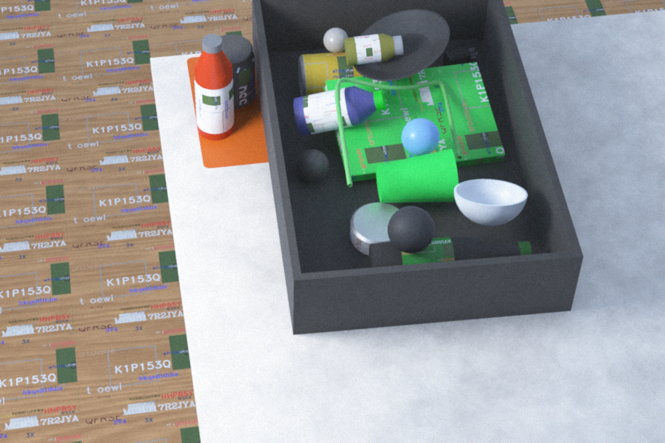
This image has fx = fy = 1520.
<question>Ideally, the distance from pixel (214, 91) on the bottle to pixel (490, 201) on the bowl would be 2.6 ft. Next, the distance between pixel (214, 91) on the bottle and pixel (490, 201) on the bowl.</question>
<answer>1.5 ft</answer>
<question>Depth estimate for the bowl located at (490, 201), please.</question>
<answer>7.3 ft</answer>
